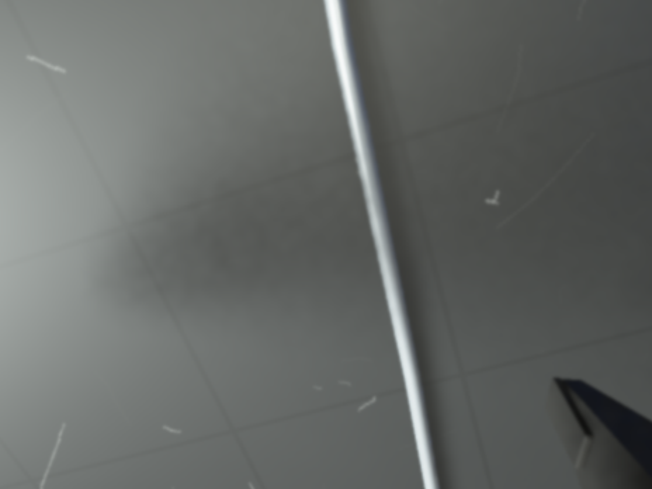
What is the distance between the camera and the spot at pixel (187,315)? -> ~4.7 inches
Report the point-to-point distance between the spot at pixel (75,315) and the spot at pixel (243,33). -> ~2.7 inches
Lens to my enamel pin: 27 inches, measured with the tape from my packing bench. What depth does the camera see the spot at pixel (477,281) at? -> ~4.6 inches
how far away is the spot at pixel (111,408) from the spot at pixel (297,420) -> ~1.7 inches
